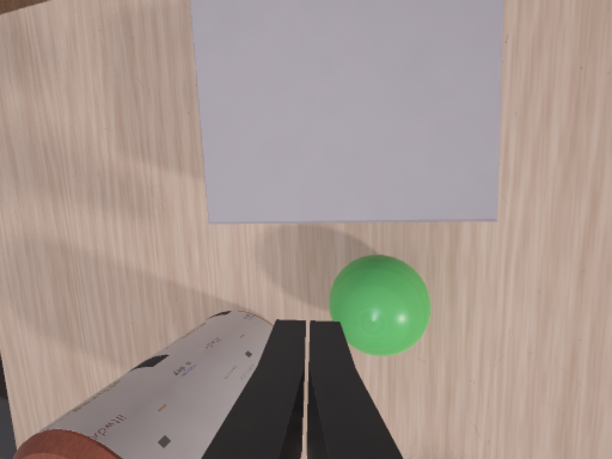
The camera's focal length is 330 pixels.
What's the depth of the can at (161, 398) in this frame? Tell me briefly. About 12.1 centimeters.
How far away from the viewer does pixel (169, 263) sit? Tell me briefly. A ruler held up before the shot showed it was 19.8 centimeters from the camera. Using the given value, 19.8 centimeters.
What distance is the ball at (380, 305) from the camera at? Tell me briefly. The camera is 12 centimeters from the ball at (380, 305).
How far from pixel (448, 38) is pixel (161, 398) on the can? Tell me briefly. 13.3 centimeters
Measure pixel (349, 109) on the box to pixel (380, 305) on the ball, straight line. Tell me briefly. It comes to 7 centimeters.
